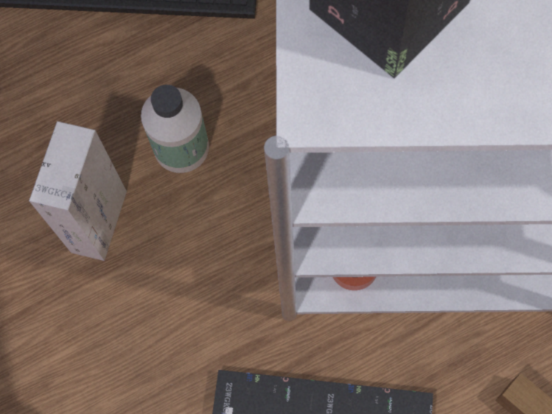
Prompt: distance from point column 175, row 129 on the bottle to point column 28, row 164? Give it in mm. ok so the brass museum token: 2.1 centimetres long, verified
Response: About 199 millimeters

